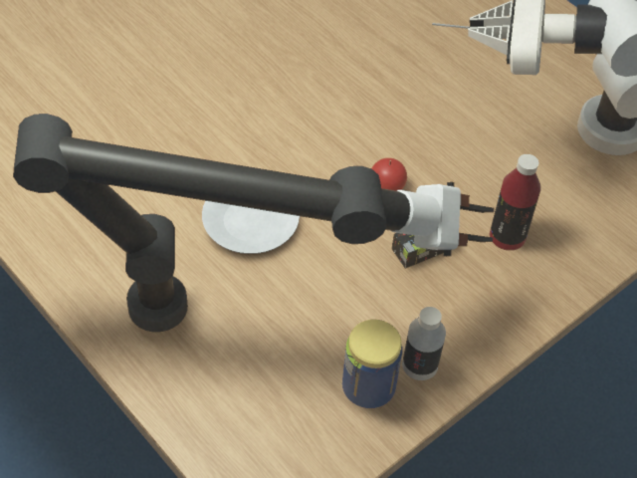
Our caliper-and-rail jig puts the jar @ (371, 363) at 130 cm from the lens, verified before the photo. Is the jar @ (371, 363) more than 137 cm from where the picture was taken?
No.
